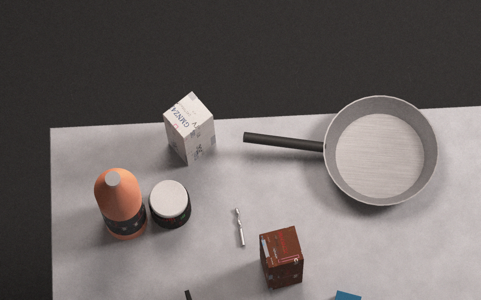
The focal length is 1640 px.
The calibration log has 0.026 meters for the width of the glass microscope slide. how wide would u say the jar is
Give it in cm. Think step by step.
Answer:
Depth ≈ 332.4 cm
Edge pixels: (150, 209), (189, 199)
Apparent size = √((189 - 150)² + (209 - 199)²) = 40 px
Actual size = depth × apparent size / focal length = 332.4 × 40 / 1640 = 8.1 cm
